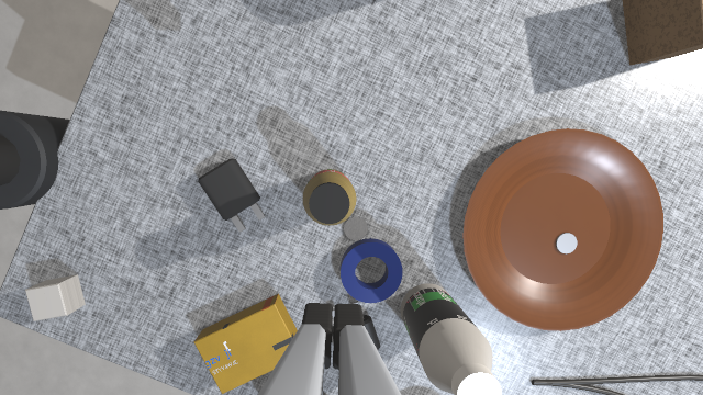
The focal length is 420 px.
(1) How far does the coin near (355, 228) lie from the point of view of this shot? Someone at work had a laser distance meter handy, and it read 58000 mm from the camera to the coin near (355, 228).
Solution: That 58000 mm doesn't fit this picture. I'd estimate 419 mm.
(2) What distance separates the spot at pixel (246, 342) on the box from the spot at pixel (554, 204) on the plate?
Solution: 328 mm
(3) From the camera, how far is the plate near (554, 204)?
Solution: 424 mm
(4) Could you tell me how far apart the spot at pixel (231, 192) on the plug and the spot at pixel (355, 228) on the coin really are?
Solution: 123 mm
